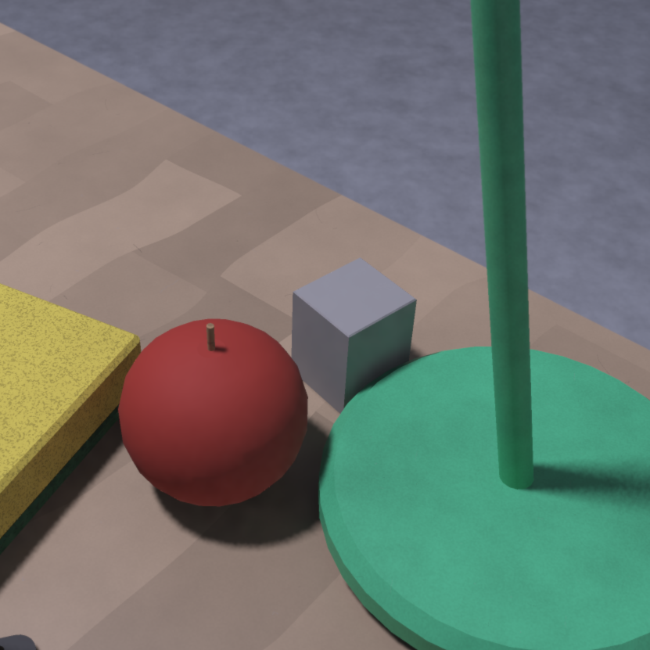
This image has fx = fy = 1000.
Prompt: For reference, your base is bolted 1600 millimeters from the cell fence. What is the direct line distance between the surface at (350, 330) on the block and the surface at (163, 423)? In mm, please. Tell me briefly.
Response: That's roughly 81 millimeters.

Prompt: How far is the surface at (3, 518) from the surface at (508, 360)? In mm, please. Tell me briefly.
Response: I get 173 millimeters.

